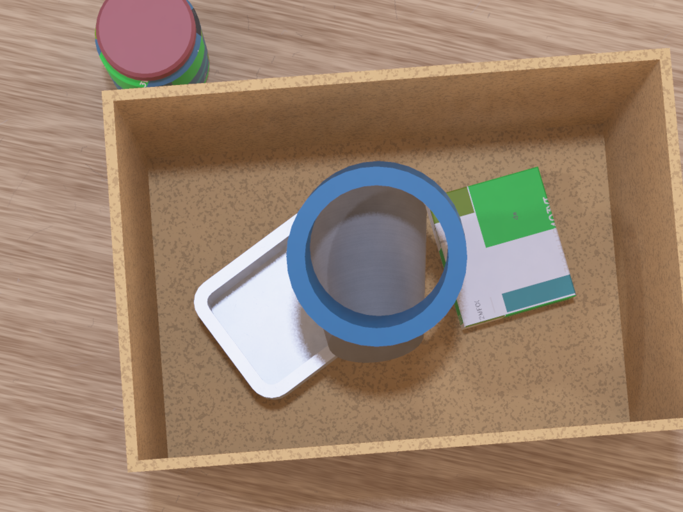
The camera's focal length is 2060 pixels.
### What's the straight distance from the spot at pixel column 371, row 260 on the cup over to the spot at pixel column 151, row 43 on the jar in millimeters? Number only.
181

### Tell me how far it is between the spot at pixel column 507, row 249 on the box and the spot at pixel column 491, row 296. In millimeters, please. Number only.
30

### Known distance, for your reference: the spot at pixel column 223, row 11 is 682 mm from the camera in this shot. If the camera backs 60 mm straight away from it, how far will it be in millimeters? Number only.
742

